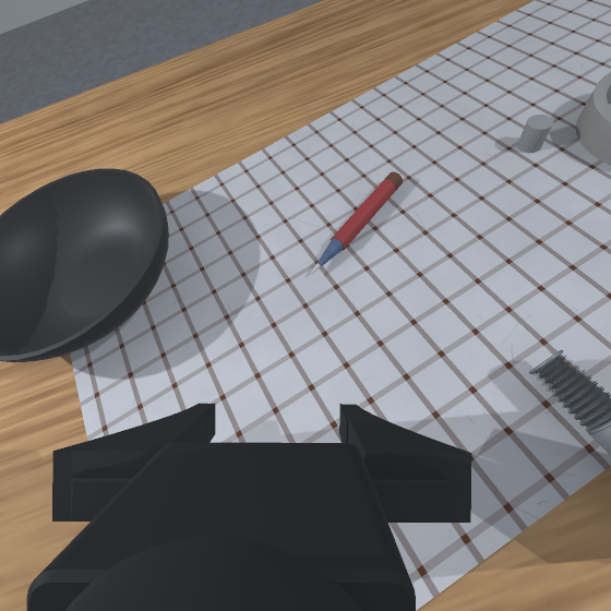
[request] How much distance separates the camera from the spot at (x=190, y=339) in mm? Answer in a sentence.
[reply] The scene depth at the spot at (x=190, y=339) is 234 millimetres.
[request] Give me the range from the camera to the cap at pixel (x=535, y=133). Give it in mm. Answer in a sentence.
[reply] The range from the camera to the cap at pixel (x=535, y=133) is 243 millimetres.
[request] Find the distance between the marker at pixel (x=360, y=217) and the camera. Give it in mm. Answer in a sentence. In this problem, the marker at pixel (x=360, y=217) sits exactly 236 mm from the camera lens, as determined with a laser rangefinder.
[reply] The z-distance from the camera to the marker at pixel (x=360, y=217) is 236 millimetres.
